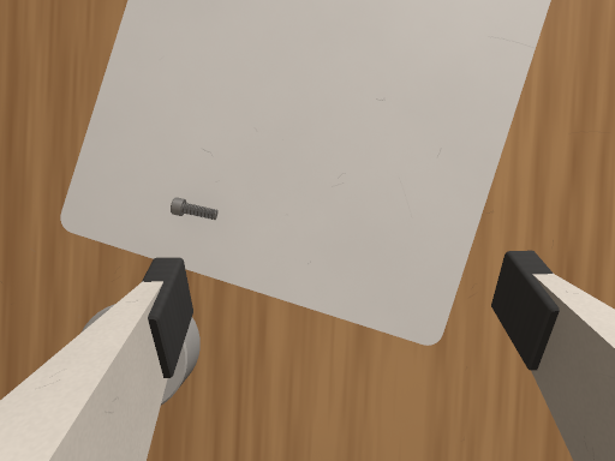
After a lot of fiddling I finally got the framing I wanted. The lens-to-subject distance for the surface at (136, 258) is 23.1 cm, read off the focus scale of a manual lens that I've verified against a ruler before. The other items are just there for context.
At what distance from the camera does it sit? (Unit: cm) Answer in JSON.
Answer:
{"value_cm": 23.1}
